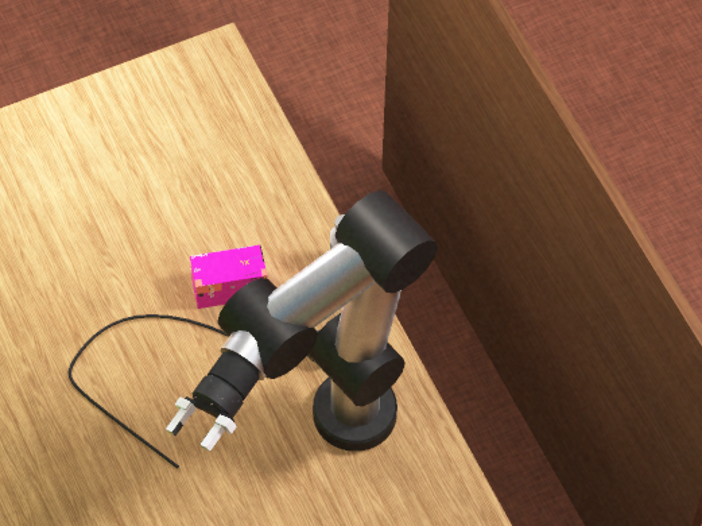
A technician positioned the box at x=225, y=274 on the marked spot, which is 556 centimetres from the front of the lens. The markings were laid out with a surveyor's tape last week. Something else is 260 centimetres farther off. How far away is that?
816 centimetres

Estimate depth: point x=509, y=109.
around 571 centimetres

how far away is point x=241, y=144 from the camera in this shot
around 584 centimetres

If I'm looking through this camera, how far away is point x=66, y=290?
around 564 centimetres

